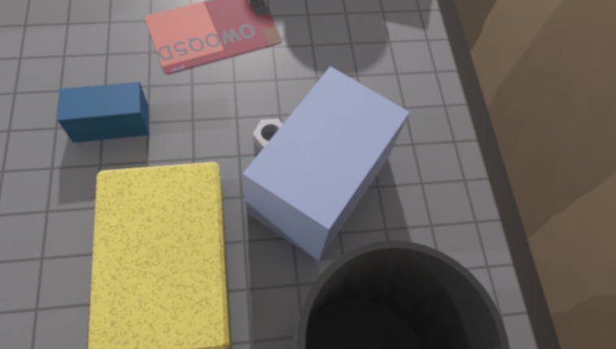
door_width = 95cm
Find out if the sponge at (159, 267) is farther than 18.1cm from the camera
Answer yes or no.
Yes

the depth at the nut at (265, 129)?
Depth: 33.3cm.

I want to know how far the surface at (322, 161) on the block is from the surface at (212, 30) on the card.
Around 15.9cm, point to point.

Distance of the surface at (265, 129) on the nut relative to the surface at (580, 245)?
I'd say 68.8cm.

